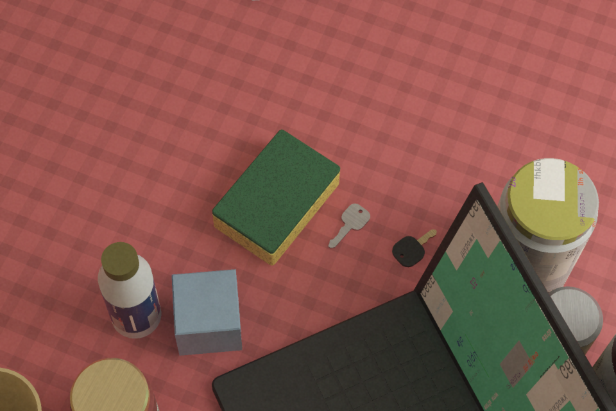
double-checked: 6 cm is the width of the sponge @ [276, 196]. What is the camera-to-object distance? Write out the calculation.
Real size ~ 6.0 cm, as given
Endpoints: (245, 170), (308, 222)
Size in pixels = sqrt((308 - 245)**2 + (222 - 170)**2) = 82 px
Focal length ~ 1250 px
Depth = focal length * real size / size in pixels = 1250 * 6.0 / 82 = 91.5 cm
